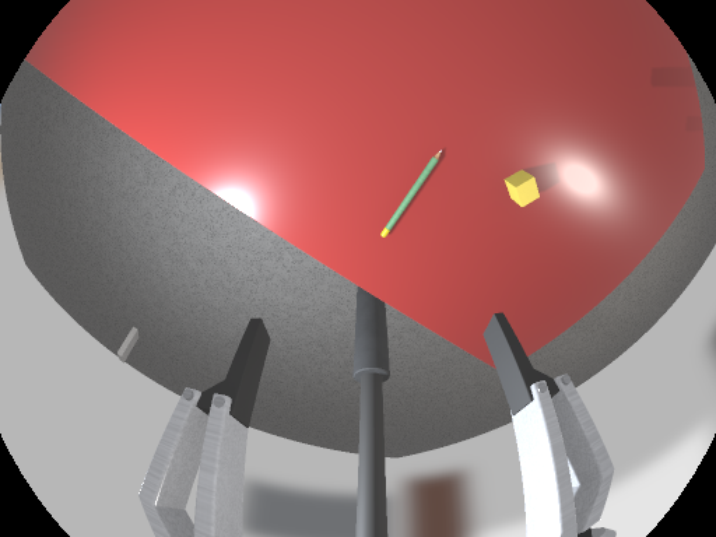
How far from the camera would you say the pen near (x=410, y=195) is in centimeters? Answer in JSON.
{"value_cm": 29.7}

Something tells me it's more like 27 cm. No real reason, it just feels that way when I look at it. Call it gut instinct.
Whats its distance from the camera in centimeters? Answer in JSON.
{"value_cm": 29.7}

